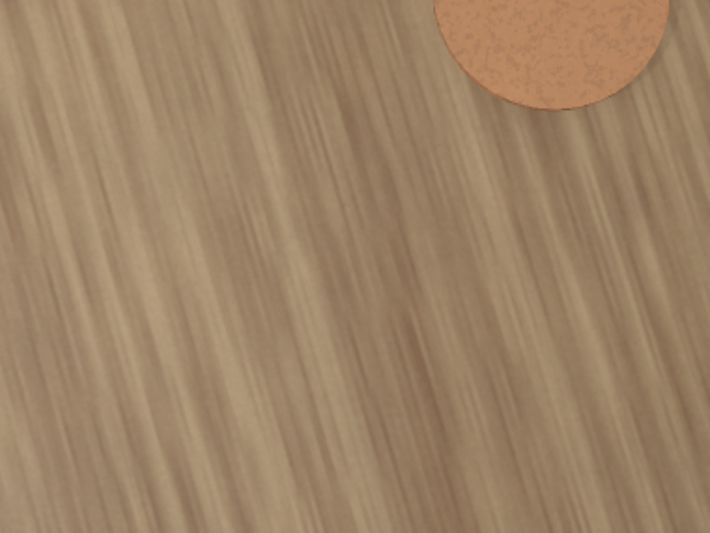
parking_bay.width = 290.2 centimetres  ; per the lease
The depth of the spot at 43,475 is 34.1 centimetres.
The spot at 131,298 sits 34.3 centimetres from the camera.
